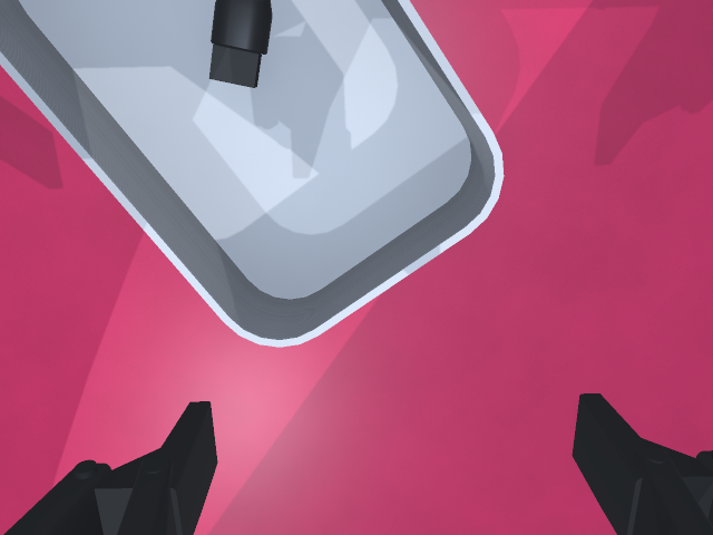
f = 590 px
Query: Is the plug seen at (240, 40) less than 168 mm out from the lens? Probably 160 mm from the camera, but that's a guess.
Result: no
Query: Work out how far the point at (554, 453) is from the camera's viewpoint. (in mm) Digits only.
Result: 272
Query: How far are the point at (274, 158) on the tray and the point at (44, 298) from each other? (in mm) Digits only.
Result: 115
